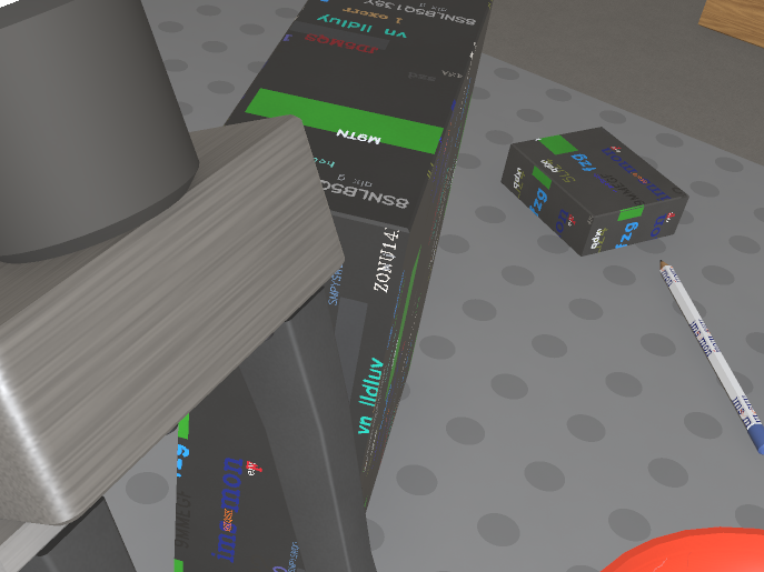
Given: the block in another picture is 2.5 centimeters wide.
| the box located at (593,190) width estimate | 9.3 centimeters |
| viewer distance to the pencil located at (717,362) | 54.4 centimeters |
